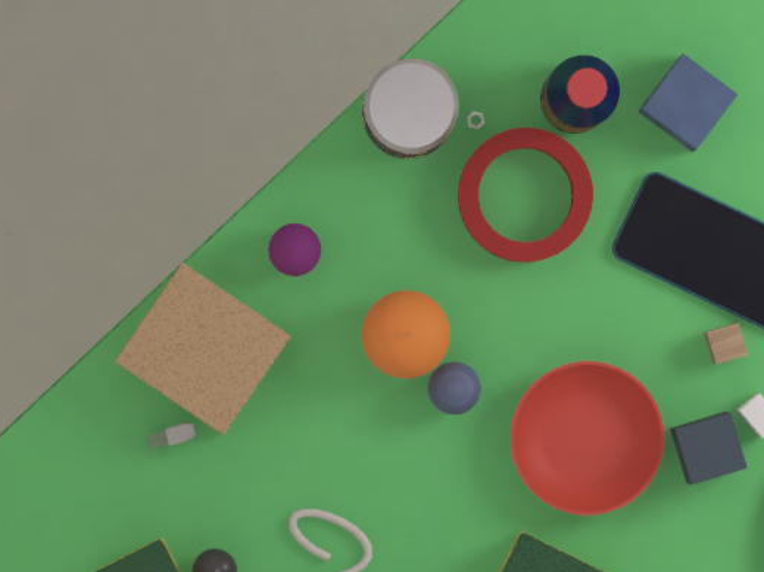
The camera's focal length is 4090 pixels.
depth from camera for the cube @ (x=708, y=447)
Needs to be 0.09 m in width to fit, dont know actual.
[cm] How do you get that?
Real size ≈ 4.9 cm
Edges: (678, 457), (737, 439)
Size in the image = √((737 - 678)² + (457 - 439)²) = 62 px
Depth = focal length × real size / size in the image = 4090 × 4.9 / 62 = 323.2 cm
